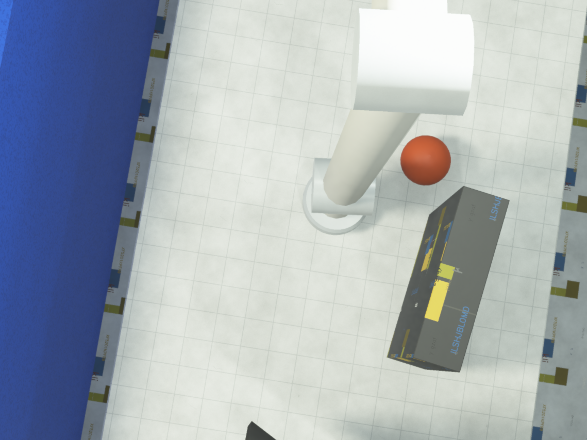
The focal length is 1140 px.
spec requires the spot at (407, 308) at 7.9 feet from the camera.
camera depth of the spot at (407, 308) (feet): 4.7
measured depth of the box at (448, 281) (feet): 4.1
